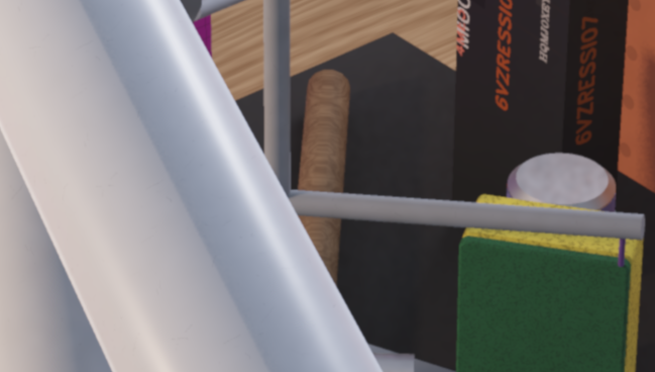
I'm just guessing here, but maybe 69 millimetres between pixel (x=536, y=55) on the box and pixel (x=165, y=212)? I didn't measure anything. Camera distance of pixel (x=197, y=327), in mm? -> 920 millimetres
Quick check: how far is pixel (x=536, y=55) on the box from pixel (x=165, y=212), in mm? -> 735 millimetres
